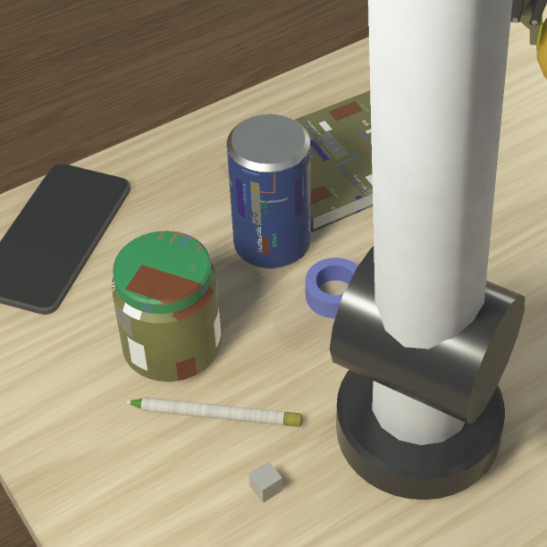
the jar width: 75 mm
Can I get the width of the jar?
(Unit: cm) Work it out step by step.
Actual size ≈ 7.5 cm (given)
There's nothing to calculate: the width is 7.5 cm.
